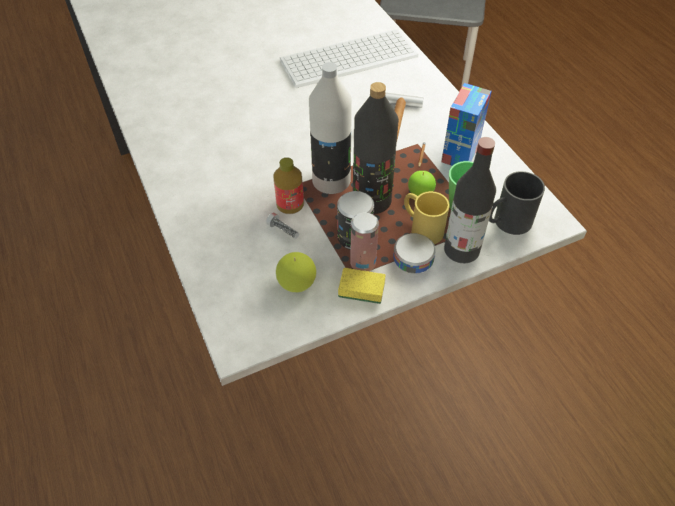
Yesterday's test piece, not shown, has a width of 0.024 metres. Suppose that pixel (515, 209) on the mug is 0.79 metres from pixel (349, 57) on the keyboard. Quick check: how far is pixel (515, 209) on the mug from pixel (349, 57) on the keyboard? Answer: 0.79 metres
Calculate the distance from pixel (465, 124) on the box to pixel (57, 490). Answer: 1.81 metres
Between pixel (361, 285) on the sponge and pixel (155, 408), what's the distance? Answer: 1.3 metres
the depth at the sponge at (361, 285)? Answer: 1.47 metres
